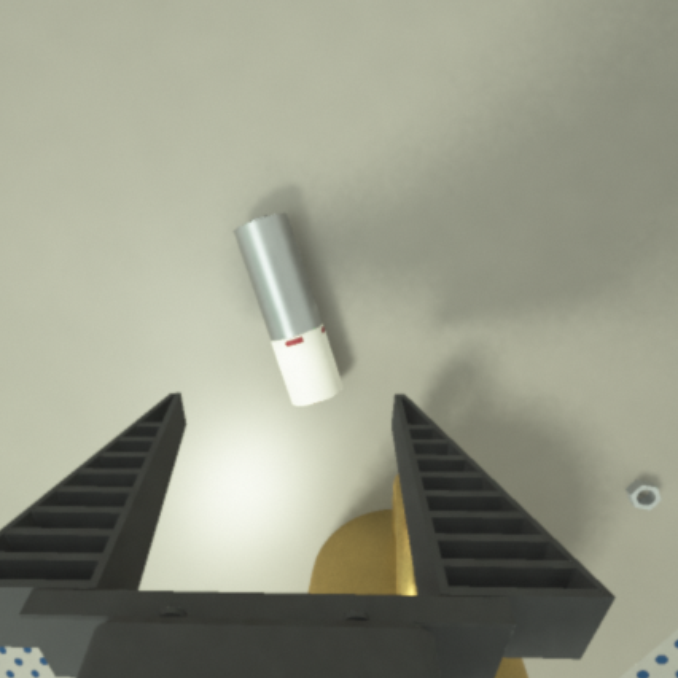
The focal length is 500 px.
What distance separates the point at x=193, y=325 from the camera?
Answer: 0.207 m
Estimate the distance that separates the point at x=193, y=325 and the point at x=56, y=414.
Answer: 0.08 m
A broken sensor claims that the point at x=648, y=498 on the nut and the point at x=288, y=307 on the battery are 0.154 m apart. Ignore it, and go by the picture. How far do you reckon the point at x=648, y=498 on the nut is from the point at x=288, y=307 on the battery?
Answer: 0.159 m
